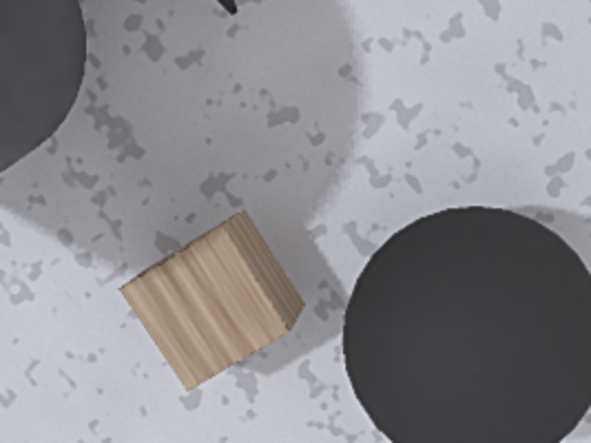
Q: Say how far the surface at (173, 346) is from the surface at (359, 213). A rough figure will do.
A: about 5 cm
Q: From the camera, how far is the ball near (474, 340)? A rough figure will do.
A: about 20 cm
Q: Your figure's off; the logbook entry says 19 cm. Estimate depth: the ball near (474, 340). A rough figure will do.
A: 19 cm
